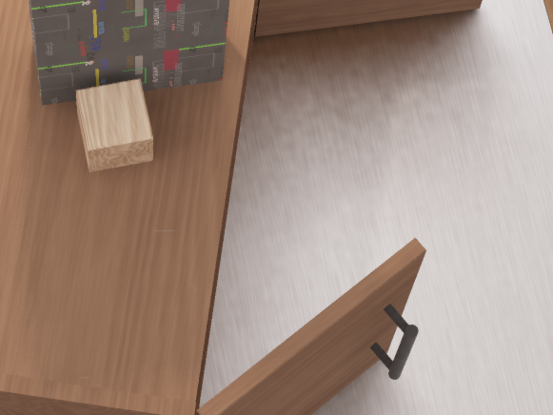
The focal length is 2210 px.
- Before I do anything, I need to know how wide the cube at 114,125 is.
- 0.05 m.
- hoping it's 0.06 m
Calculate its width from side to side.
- 0.05 m.
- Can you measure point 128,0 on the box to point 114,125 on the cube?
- 0.14 m.
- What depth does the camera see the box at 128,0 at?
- 1.65 m.
